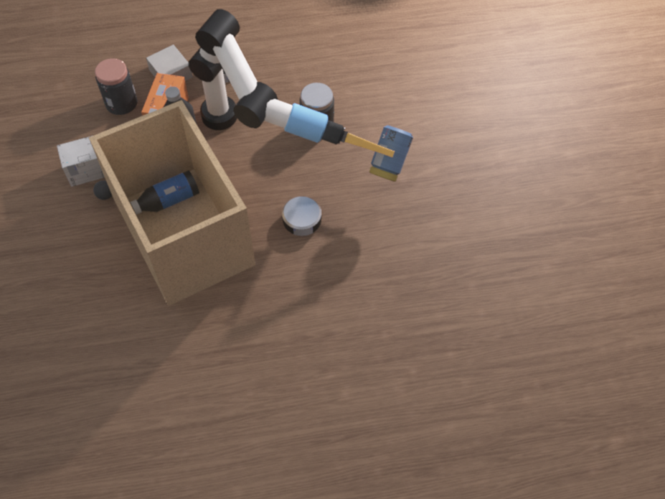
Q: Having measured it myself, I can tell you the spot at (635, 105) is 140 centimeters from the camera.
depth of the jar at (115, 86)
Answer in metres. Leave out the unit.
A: 1.32
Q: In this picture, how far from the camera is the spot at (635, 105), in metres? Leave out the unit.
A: 1.4
